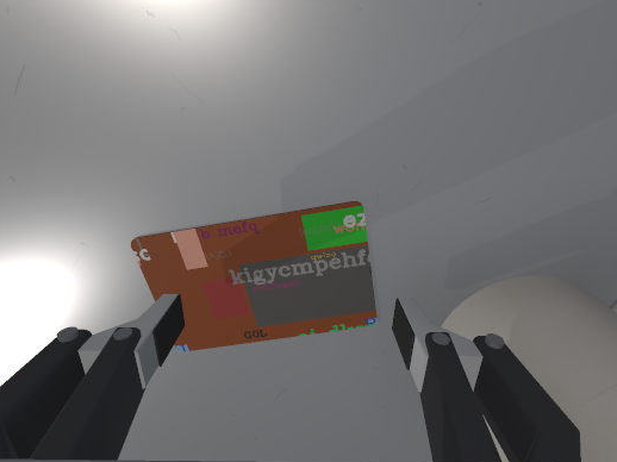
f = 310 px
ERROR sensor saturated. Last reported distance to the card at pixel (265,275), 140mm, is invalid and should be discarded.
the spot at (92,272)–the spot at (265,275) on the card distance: 67mm
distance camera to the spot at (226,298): 124mm
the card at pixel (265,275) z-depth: 120mm
